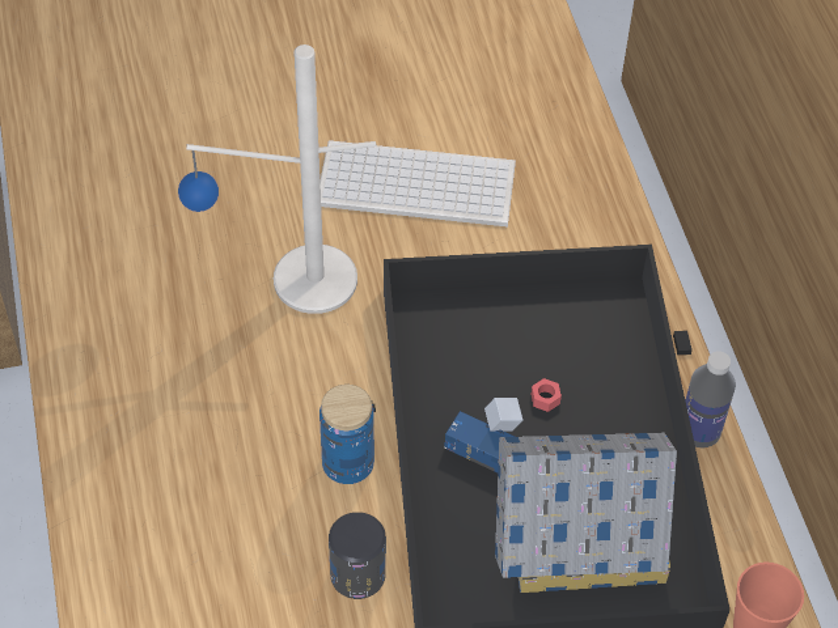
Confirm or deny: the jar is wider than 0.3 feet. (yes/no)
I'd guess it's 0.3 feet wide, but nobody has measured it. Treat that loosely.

no

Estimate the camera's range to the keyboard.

8.7 feet

